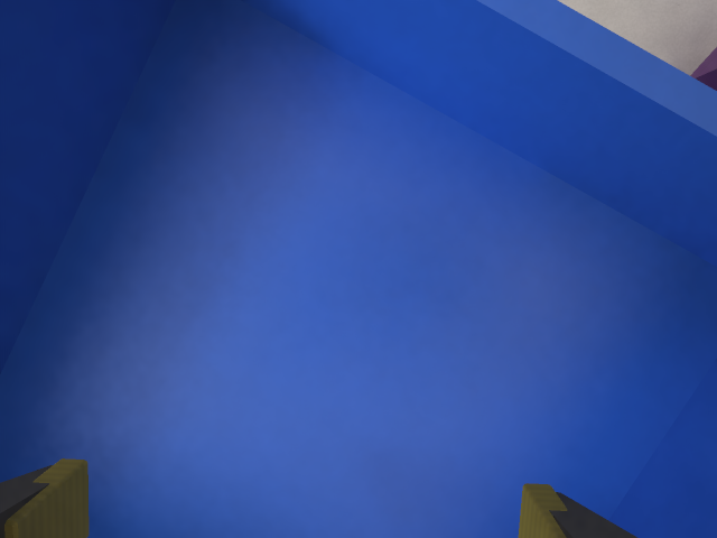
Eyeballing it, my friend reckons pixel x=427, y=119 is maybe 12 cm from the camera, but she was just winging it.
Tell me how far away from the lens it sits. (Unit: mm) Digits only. 160
